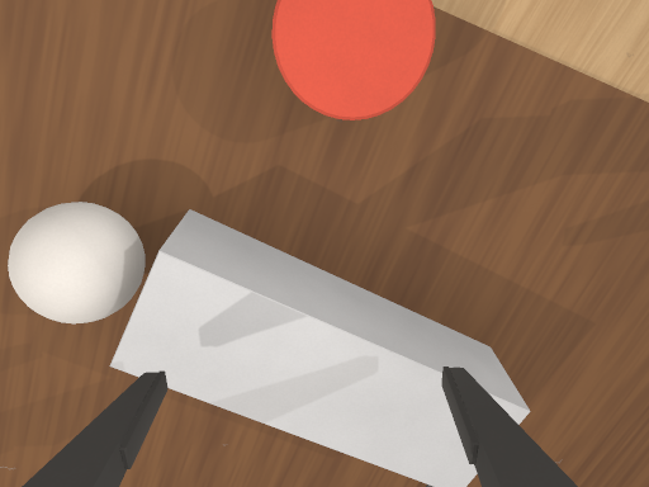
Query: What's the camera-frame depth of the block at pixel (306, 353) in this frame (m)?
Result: around 0.16 m
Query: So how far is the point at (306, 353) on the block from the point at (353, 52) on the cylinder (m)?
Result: around 0.097 m
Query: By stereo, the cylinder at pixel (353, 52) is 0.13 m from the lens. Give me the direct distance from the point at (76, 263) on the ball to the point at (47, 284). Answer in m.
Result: around 0.011 m
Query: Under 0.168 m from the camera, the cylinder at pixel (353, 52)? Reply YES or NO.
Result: YES
